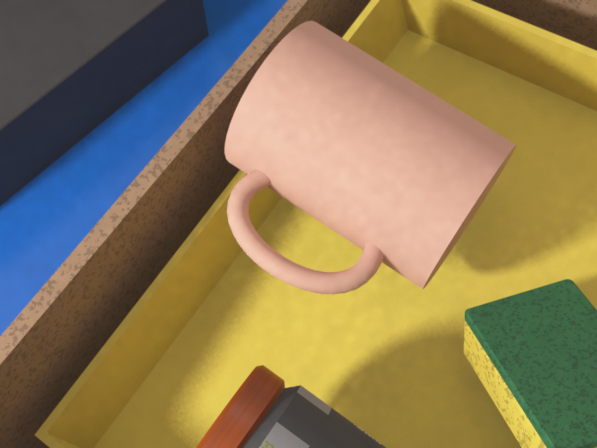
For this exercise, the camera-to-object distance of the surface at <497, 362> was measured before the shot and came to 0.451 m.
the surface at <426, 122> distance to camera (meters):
0.463
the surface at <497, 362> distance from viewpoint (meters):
0.451
